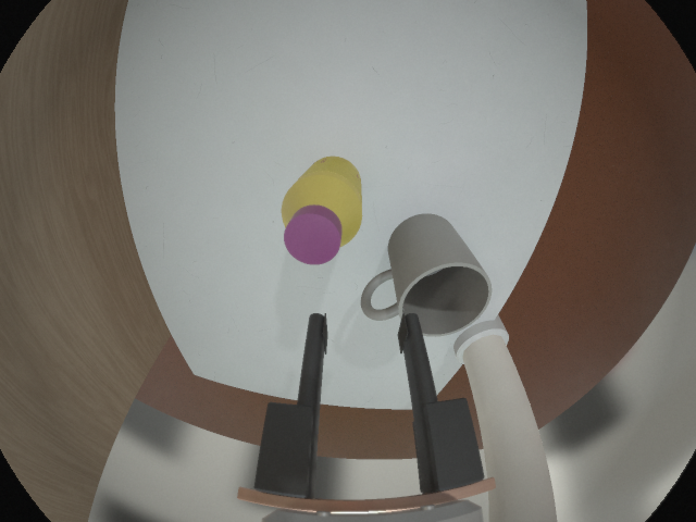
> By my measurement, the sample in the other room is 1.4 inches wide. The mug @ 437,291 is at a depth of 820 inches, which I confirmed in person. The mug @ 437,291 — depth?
Roughly 9.5 inches. The 820 inches figure must have the wrong number or unit.
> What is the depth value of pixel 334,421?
About 86 inches.
